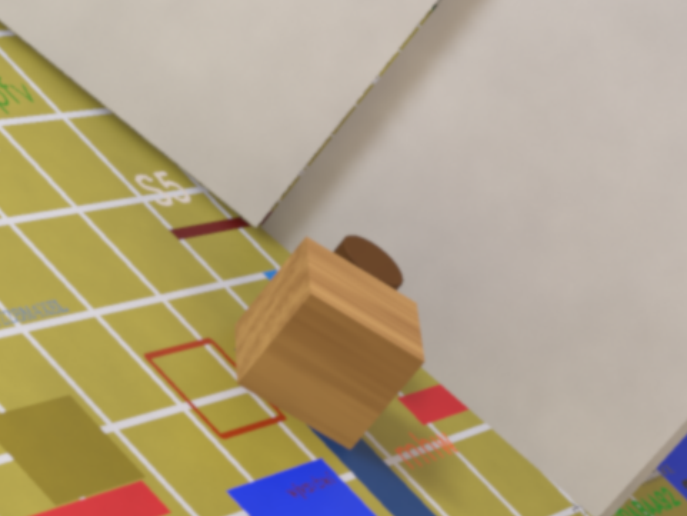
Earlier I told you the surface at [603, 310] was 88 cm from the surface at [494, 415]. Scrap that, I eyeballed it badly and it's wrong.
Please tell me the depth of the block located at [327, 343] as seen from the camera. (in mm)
approximately 974 millimetres
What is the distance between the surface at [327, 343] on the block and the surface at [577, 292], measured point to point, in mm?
approximately 119 millimetres
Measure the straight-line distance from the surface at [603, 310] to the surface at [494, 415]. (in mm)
approximately 56 millimetres
